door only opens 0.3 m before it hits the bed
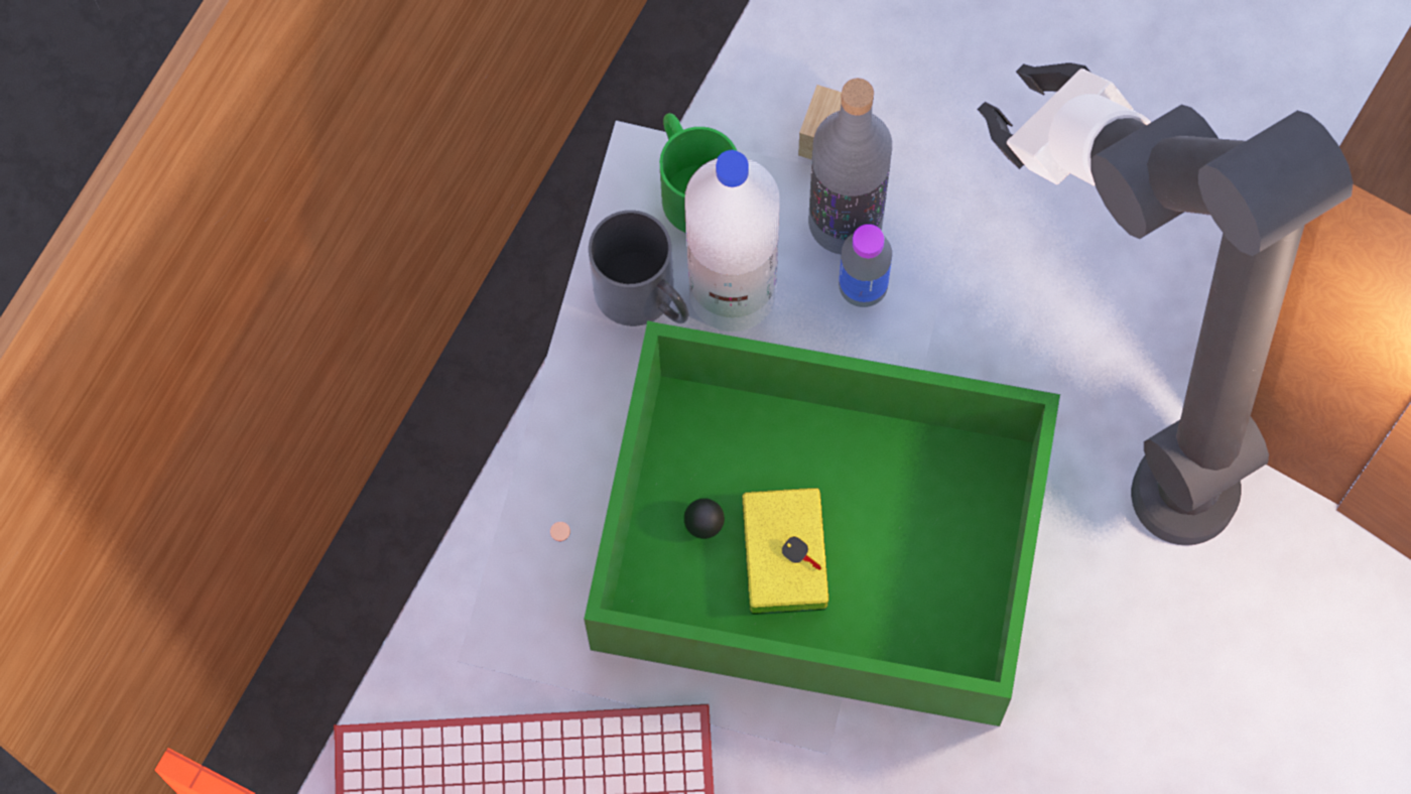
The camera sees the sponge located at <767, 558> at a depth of 2.7 m.
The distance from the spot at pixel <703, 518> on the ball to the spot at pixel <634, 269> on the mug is 0.3 m.
